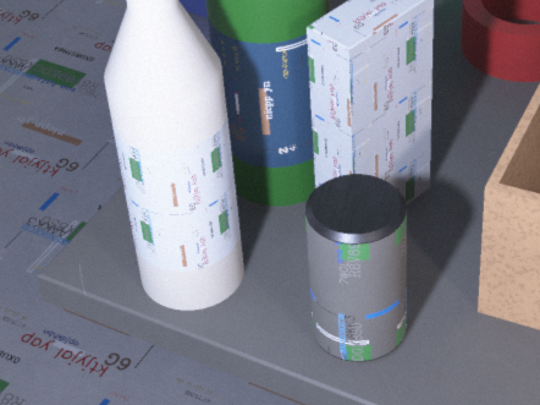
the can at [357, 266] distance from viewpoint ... 89 cm
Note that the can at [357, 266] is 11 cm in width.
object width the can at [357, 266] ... 11 cm
